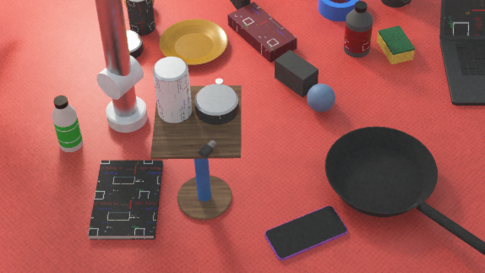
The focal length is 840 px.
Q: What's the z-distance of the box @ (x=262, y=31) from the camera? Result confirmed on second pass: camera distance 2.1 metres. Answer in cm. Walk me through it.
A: Distance = 210.0 cm (as stated)
No estimate is needed, so the answer is 210.0 cm.
